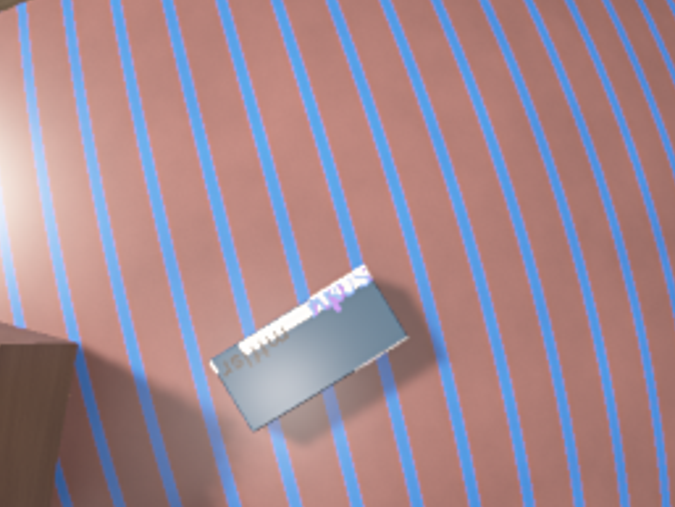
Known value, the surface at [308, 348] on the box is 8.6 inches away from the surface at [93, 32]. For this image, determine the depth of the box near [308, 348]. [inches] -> 9.8 inches
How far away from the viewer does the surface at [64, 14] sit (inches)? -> 11.4 inches
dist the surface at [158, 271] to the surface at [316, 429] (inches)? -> 4.4 inches
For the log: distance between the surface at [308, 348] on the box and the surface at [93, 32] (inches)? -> 8.6 inches
